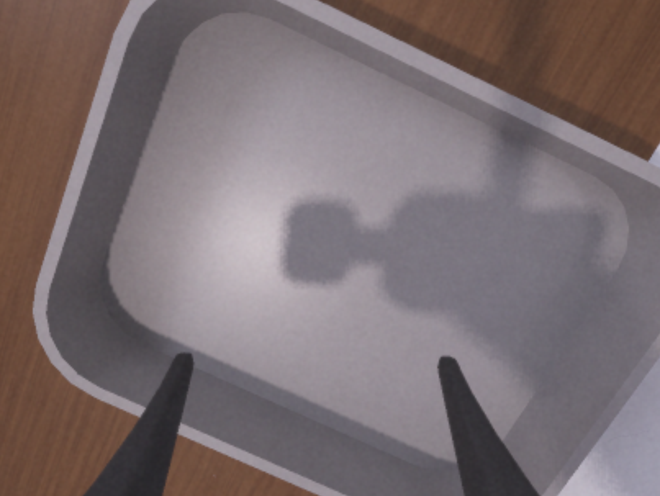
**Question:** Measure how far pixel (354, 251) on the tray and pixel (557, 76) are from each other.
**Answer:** ~11.6 centimeters

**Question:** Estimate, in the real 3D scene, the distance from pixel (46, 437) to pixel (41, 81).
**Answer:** ~19.2 centimeters

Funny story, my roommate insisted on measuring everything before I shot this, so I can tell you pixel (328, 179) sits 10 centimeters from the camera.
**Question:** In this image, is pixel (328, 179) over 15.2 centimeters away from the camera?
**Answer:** nope

